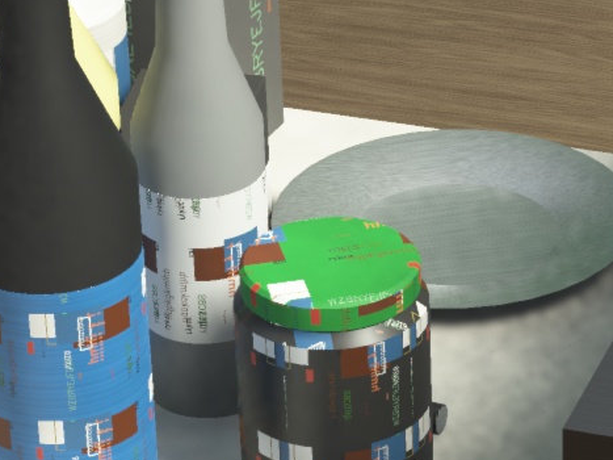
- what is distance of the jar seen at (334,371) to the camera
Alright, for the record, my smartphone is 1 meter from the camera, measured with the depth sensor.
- around 1.6 meters
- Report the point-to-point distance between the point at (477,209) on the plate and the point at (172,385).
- around 0.23 meters
